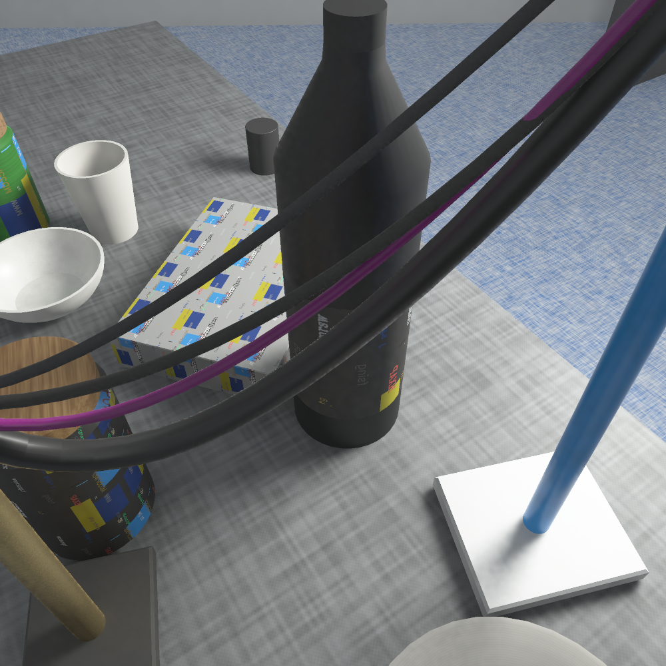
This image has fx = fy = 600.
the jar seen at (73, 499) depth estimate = 358 mm.
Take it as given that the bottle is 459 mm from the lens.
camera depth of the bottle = 459 mm.
